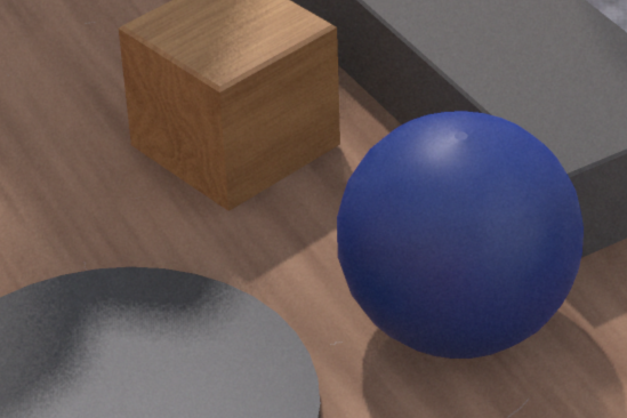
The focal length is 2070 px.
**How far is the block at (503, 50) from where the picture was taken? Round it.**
Depth: 53 centimetres.

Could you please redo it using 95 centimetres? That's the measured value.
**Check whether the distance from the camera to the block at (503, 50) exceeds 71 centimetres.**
yes

